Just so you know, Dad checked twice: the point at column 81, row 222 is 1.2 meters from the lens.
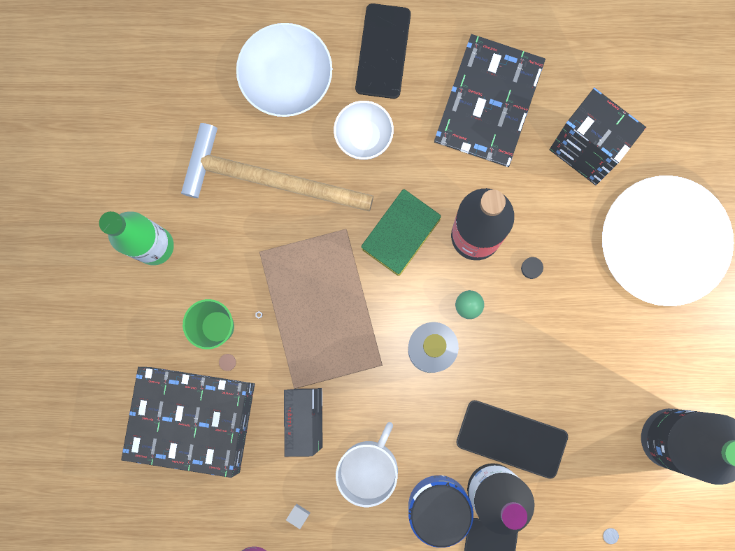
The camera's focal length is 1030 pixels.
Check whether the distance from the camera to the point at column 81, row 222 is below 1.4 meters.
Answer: yes
